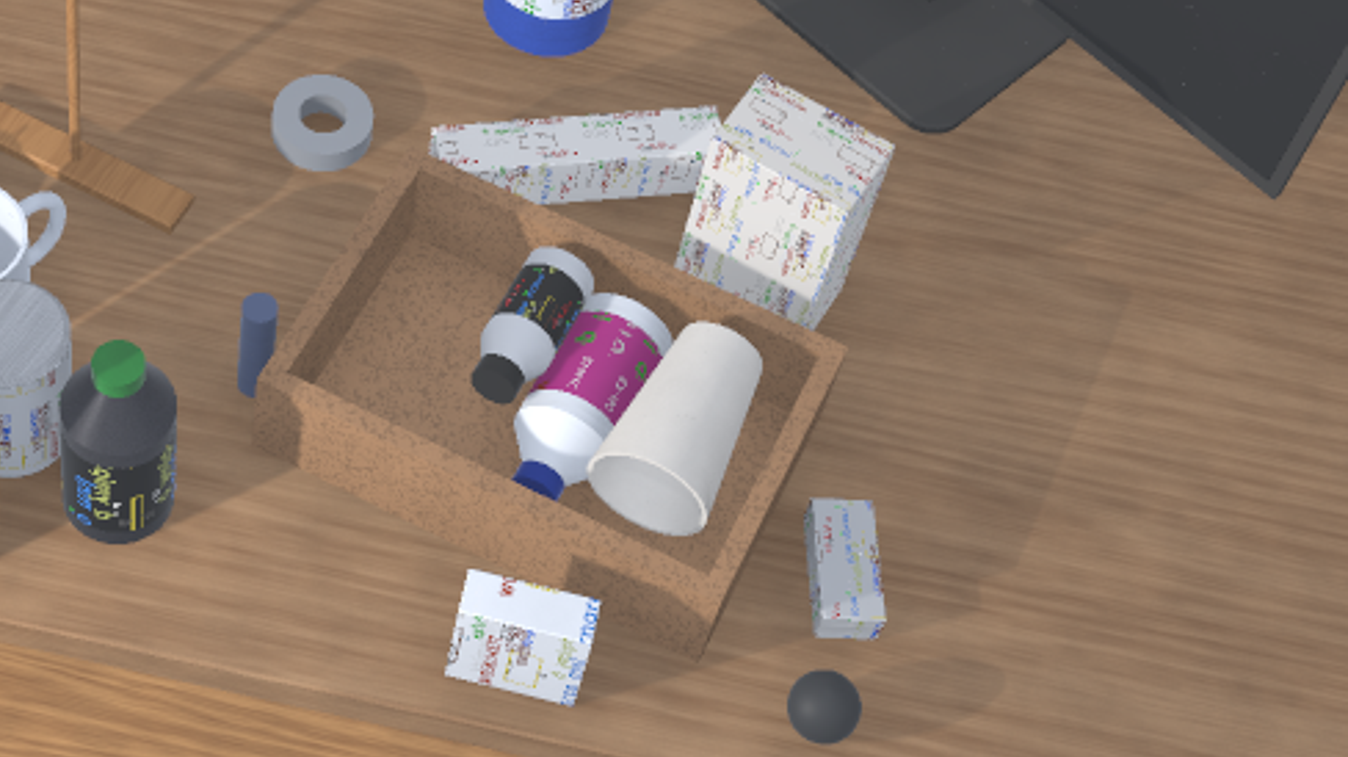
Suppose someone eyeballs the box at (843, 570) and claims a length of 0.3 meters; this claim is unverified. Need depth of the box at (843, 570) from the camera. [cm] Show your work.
Physical size ≈ 8.4 cm
Edge pixels: (838, 501), (850, 636)
Size in pixels = √((850 - 838)² + (636 - 501)²) = 136 px
Focal length ≈ 2720 px
Distance from the camera = focal length × physical size / size in pixels = 2720 × 8.4 / 136 = 168.0 cm
